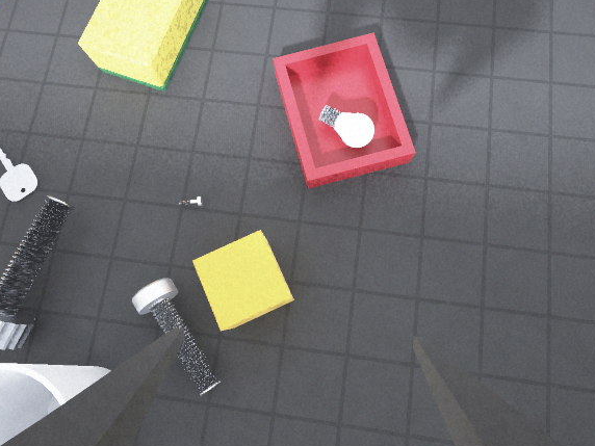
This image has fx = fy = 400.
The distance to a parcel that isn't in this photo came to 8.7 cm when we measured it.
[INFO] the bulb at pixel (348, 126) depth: 30 cm
